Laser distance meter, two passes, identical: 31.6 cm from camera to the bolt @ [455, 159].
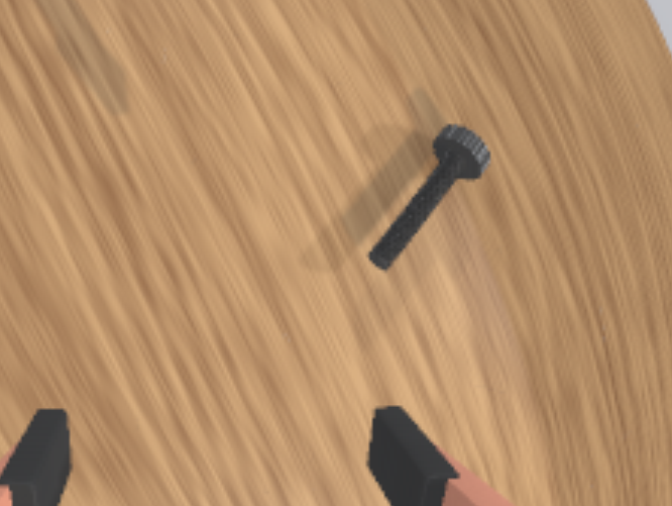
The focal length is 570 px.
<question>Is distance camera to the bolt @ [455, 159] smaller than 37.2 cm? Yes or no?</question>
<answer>Yes</answer>
